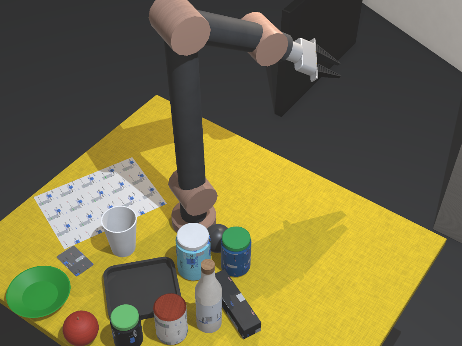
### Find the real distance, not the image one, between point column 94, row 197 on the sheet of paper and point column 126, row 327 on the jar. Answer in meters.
0.51 metres

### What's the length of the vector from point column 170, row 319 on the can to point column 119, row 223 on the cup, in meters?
0.35 metres

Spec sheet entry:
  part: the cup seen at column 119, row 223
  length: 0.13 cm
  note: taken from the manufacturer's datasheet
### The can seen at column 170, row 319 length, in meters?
0.13 metres

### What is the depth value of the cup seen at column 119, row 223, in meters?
1.83 metres

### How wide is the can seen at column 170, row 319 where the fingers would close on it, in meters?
0.07 metres

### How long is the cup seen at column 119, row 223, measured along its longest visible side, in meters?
0.13 cm can't be right. It looks like about 0.13 metres.

